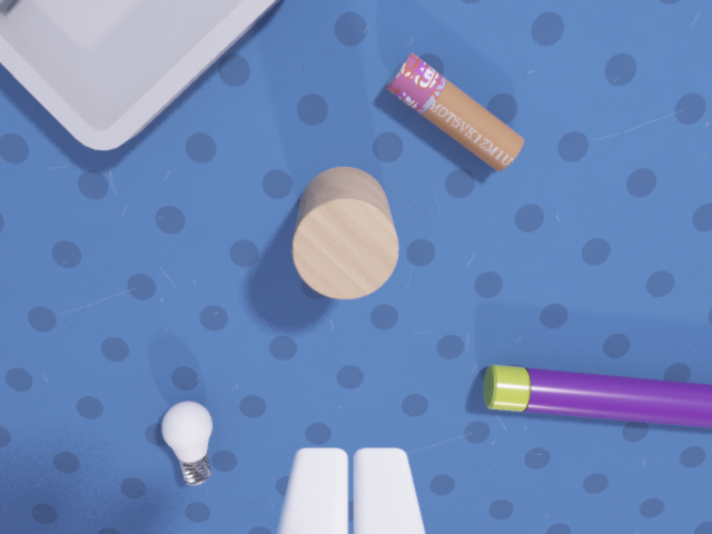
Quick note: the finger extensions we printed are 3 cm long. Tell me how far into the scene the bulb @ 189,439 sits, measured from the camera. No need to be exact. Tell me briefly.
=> Depth: 27 cm.
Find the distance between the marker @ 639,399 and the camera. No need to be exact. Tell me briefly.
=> Around 27 cm.
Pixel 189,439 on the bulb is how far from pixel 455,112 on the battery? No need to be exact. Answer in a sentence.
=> I get 16 cm.
